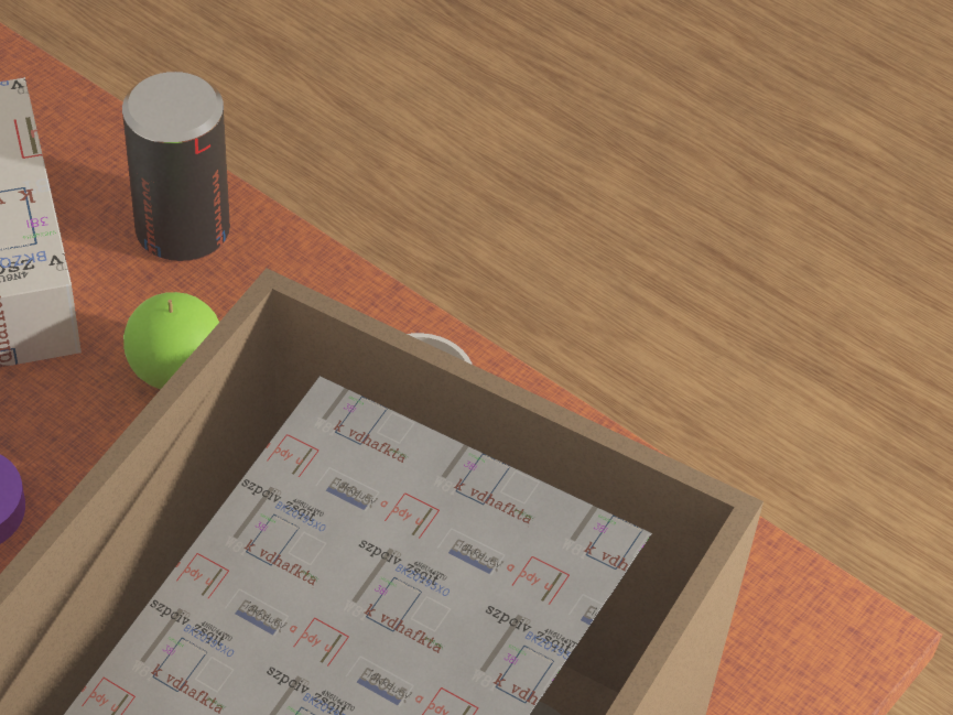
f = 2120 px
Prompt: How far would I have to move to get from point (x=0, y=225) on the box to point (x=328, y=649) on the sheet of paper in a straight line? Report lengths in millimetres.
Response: 480

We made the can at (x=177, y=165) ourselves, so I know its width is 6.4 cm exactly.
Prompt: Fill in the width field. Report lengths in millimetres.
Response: 64

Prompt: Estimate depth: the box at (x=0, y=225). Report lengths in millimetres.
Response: 1387

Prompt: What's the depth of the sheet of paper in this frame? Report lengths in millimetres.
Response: 1038

